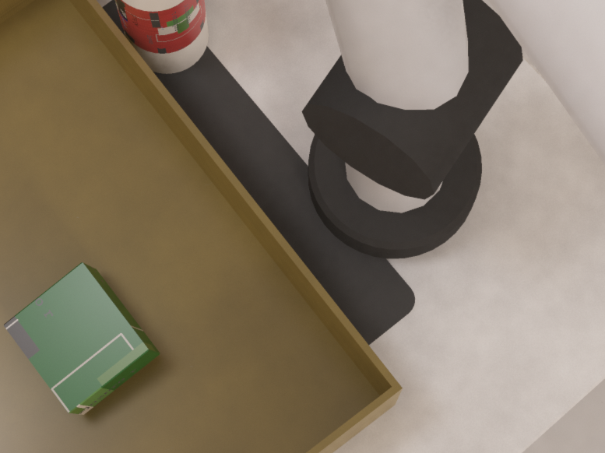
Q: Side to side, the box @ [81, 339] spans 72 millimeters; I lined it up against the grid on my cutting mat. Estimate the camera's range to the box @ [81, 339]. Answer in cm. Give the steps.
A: Actual span = 7.2 cm (as stated)
Edge pixels: (38, 372), (124, 306)
Span in the image = √((124 - 38)² + (372 - 306)²) = 108 px
Focal length ≈ 1540 px
Depth = focal length · actual span / span in the image = 1540 · 7.2 / 108 = 102.7 cm
